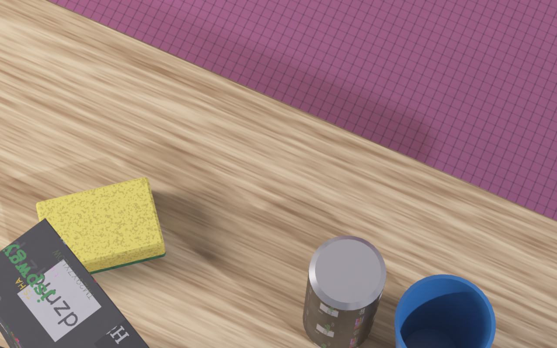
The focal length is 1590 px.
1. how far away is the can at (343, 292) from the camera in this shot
107.7cm.
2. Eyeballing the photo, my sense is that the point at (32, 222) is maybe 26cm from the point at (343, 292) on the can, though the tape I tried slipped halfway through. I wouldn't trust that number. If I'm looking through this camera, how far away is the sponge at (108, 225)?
119.7cm.
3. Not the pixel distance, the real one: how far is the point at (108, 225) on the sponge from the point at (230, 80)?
16.4cm.
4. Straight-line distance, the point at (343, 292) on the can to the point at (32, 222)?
28.2cm.
